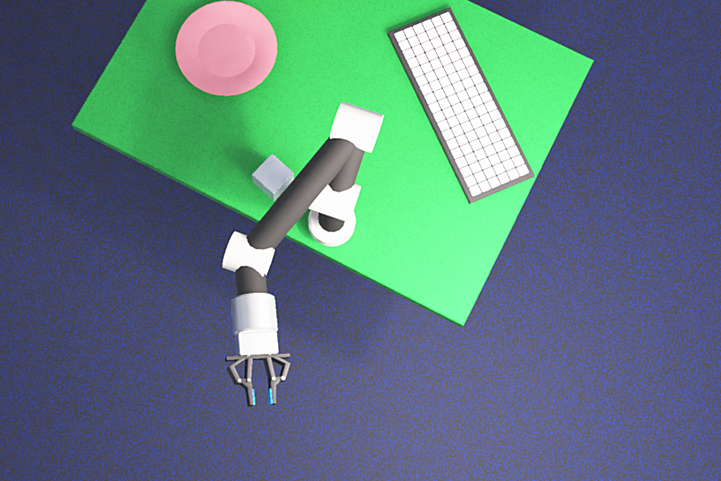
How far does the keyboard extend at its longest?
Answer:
about 36 centimetres
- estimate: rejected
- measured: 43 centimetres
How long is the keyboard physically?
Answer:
43 centimetres
